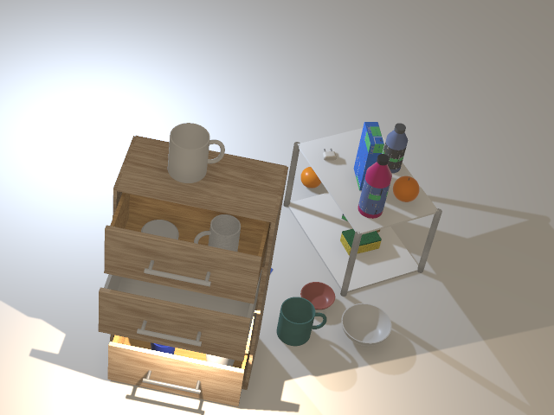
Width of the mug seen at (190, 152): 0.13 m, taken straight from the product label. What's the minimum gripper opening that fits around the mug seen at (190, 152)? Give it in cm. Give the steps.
True size ≈ 13.0 cm (your figure)
Answer: 13.0 cm
